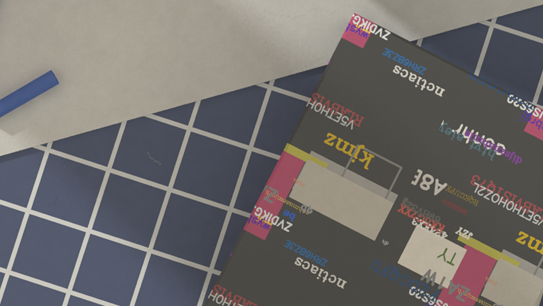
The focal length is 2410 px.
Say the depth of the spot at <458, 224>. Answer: 64.7 cm
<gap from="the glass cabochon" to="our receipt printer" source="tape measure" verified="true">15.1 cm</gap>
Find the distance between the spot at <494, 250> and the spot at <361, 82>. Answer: 5.7 cm
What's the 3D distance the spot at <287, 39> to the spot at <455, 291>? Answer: 8.7 cm
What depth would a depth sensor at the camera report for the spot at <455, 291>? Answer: 64.6 cm
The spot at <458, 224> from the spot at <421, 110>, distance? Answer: 3.2 cm
